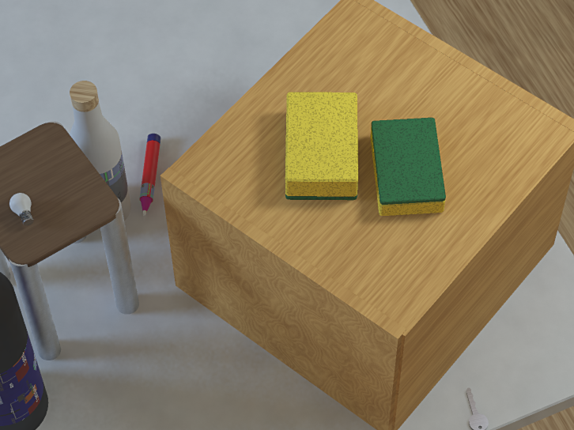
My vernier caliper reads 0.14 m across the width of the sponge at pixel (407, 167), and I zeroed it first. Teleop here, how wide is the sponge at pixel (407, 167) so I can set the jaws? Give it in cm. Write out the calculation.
Real size ≈ 14.0 cm (as stated)
There's nothing to calculate: the width is 14.0 cm.
